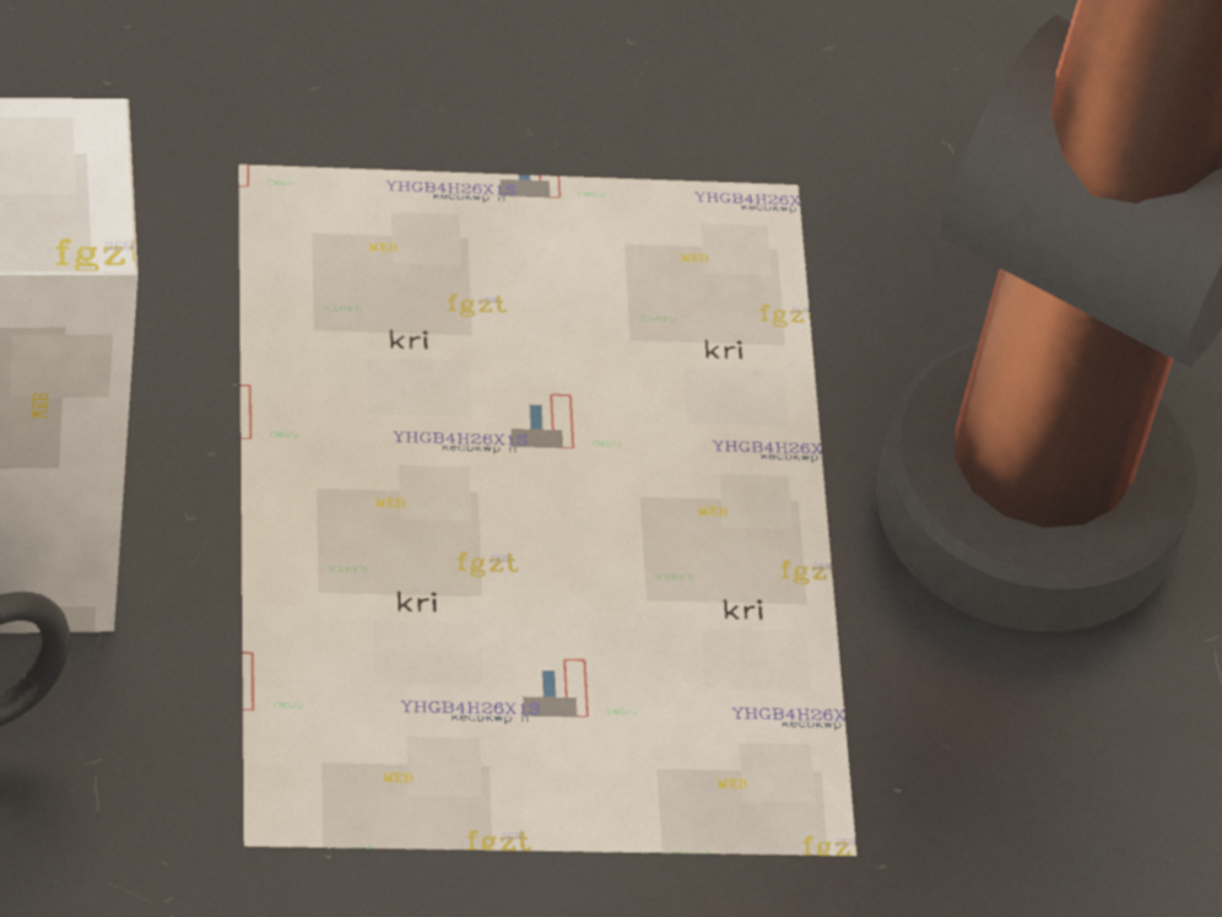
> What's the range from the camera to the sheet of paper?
1.89 m from the camera.
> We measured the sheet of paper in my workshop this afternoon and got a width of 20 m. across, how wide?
About 0.21 m, going by the photo. Is 20 m a typo?
